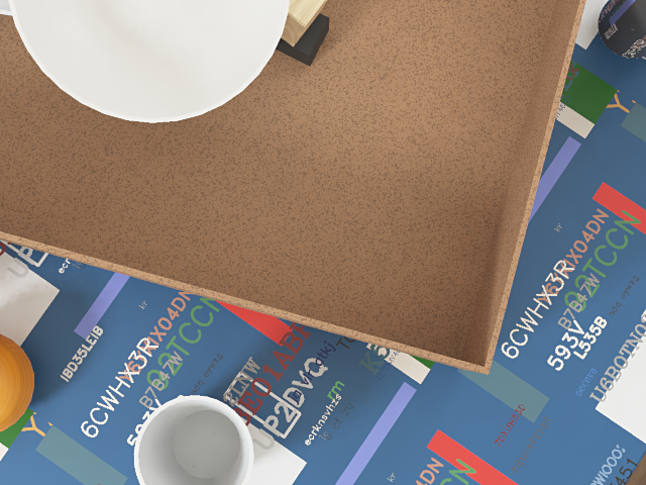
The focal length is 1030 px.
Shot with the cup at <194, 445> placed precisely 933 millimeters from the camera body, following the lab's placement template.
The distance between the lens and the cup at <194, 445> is 933 millimeters.
